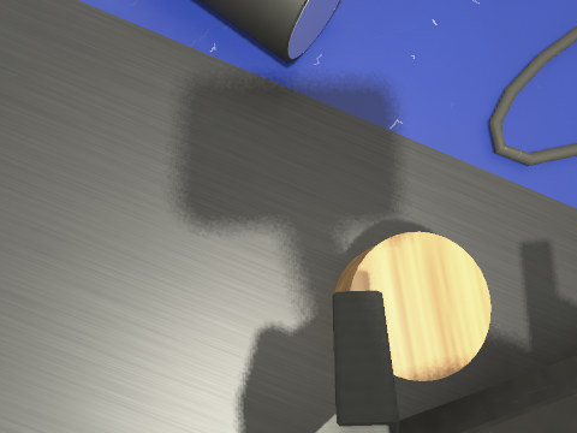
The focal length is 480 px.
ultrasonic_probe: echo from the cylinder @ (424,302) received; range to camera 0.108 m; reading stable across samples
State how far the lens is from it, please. It's 0.108 m away.
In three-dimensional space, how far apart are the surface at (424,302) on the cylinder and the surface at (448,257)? Straight line: 0.012 m.
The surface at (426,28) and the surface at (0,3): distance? 0.125 m
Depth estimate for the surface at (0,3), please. Depth: 0.141 m.
